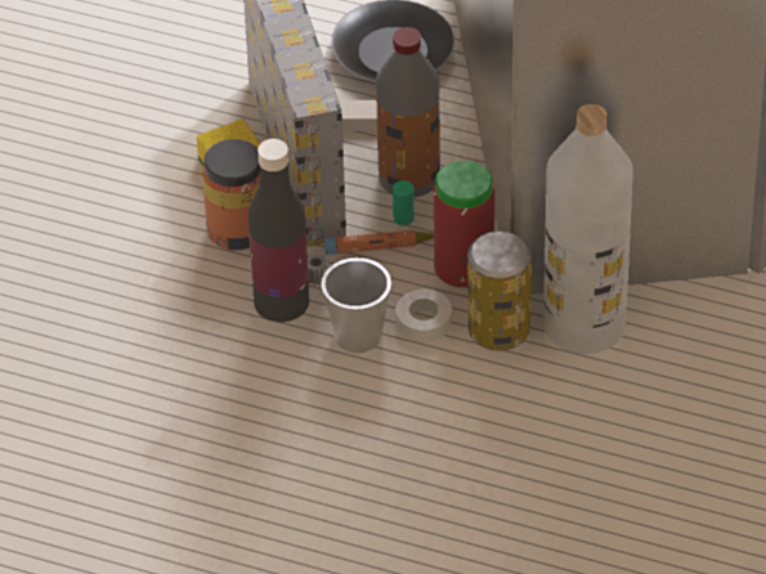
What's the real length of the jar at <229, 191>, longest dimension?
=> About 0.4 feet, I think.
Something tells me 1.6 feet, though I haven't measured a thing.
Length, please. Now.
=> 0.4 feet or so.
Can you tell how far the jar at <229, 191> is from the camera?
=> I'd estimate 12.4 feet.
